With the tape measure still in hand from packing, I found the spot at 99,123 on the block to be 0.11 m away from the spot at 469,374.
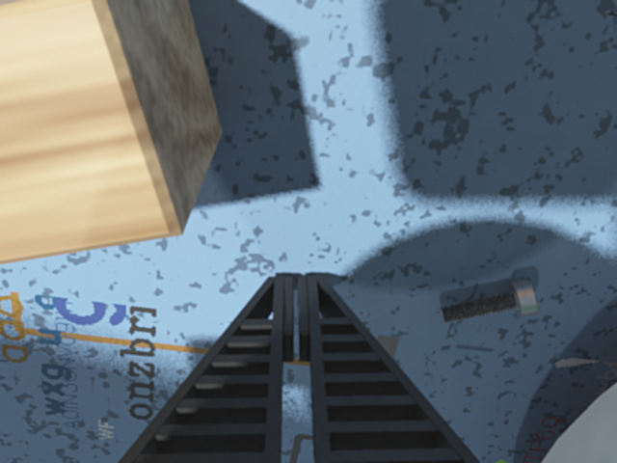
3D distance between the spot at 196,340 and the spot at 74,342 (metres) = 0.029
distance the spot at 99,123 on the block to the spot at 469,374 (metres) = 0.11
